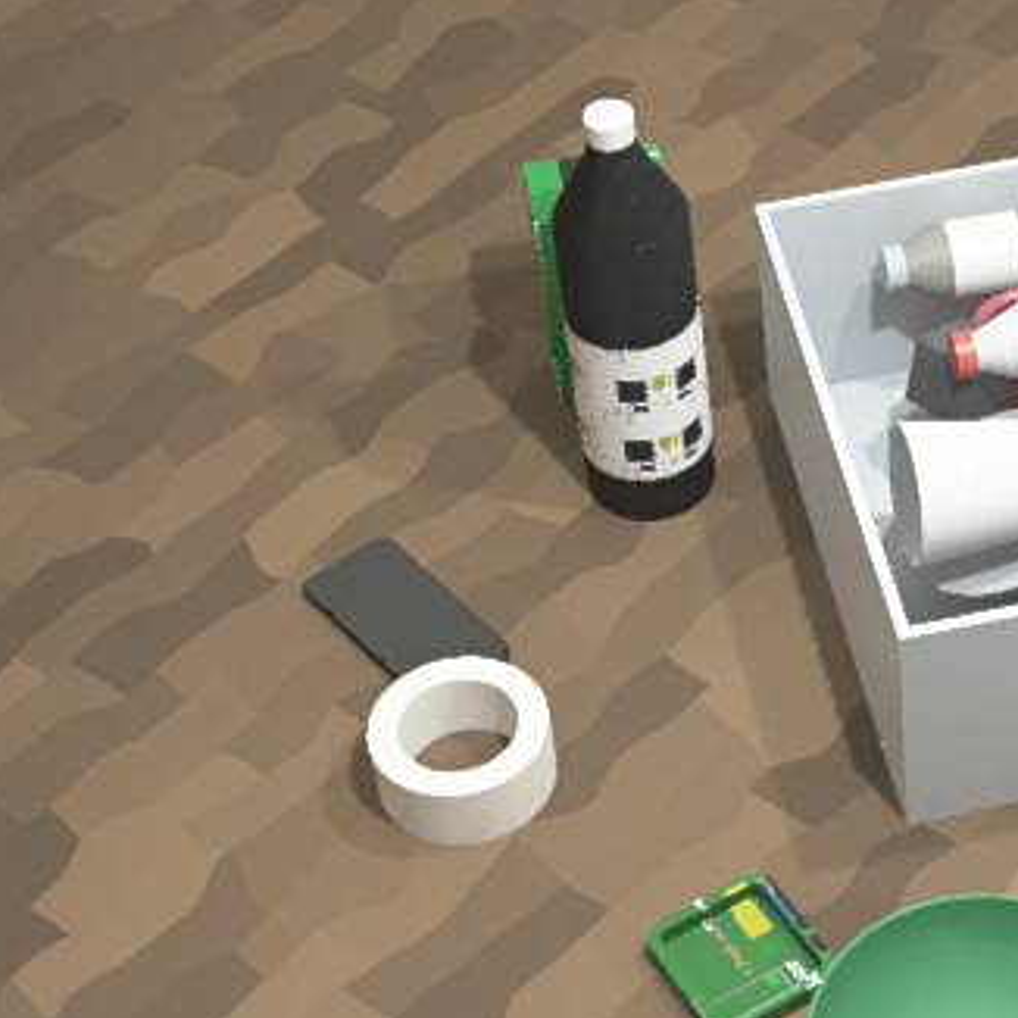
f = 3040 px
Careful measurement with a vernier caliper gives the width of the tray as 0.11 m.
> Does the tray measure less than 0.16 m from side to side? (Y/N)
Y
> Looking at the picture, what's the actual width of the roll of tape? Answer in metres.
0.13 m
